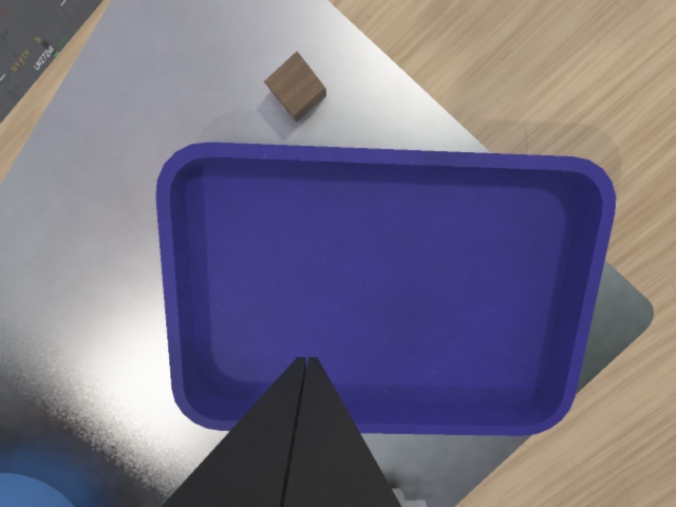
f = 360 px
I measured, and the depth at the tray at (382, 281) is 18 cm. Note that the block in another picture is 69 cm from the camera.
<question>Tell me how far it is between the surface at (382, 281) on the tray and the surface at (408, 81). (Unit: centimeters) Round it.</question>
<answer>approximately 9 cm</answer>
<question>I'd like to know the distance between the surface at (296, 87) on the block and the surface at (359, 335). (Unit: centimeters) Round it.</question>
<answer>approximately 12 cm</answer>
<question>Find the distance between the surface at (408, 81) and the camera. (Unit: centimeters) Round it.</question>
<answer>approximately 16 cm</answer>
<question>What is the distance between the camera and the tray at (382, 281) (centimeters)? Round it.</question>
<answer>18 cm</answer>
